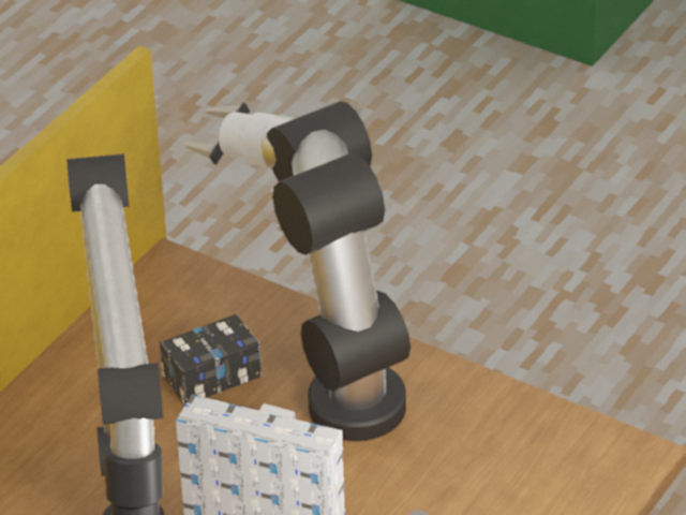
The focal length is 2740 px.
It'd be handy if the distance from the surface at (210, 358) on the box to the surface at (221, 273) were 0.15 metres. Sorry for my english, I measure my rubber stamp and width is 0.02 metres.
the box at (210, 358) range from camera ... 3.79 metres
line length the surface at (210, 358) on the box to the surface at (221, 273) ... 0.27 metres
